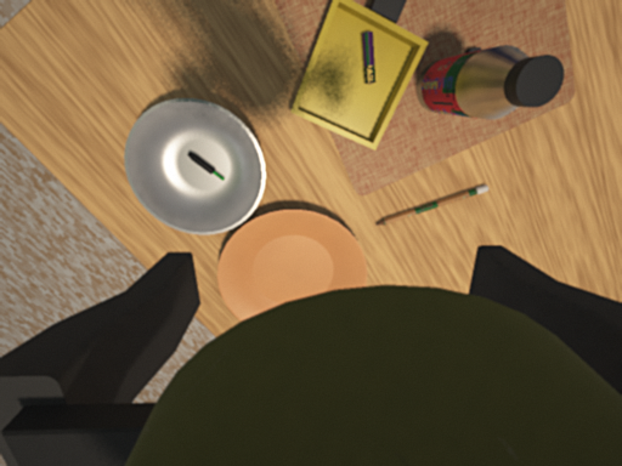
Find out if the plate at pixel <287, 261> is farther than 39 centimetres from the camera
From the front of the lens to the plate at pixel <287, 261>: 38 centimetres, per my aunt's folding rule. no
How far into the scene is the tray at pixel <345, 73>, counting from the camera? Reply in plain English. The camera is 30 centimetres from the tray at pixel <345, 73>.
